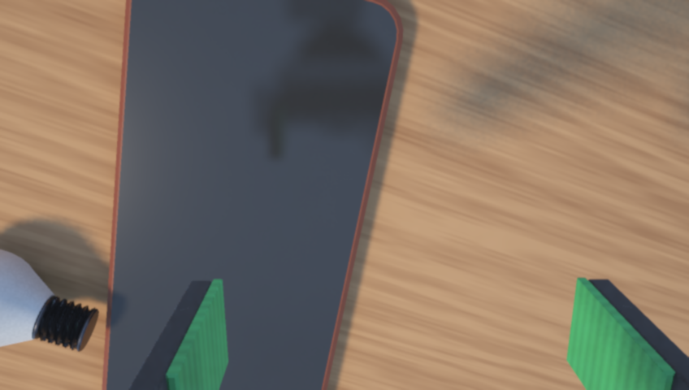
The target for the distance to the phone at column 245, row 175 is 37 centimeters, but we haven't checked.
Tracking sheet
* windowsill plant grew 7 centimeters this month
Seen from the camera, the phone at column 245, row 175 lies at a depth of 17 centimeters.
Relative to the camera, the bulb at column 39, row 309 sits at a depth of 17 centimeters.
